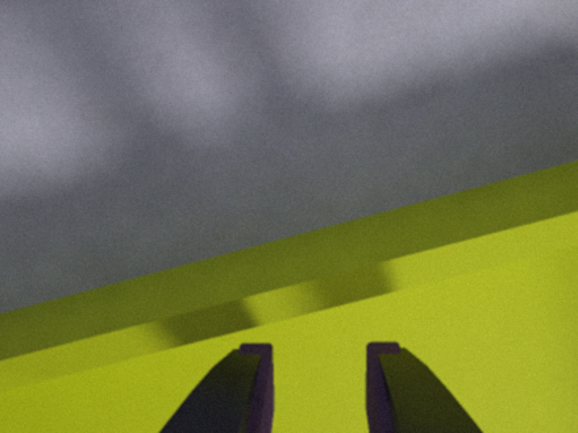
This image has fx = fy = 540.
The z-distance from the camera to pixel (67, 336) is 5.3 inches.
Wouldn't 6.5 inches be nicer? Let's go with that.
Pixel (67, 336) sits 5.3 inches from the camera.
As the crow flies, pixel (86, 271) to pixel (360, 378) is 3.4 inches.
